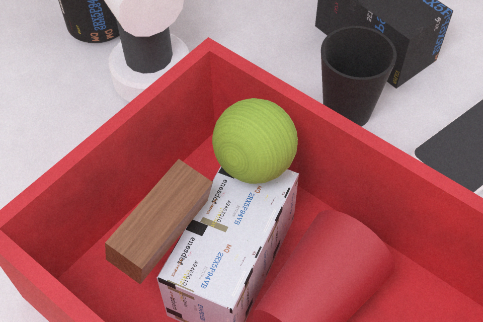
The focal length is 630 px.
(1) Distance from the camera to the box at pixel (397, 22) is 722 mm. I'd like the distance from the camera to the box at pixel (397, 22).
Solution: The box at pixel (397, 22) has a depth from the camera of 722 mm.
